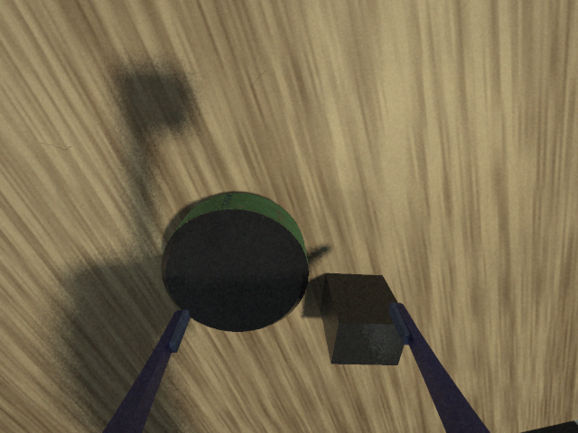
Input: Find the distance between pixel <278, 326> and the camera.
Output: 228 mm
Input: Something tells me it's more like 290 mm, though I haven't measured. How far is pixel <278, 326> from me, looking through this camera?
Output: 228 mm
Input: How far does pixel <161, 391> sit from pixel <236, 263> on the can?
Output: 172 mm
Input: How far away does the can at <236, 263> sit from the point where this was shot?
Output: 163 mm
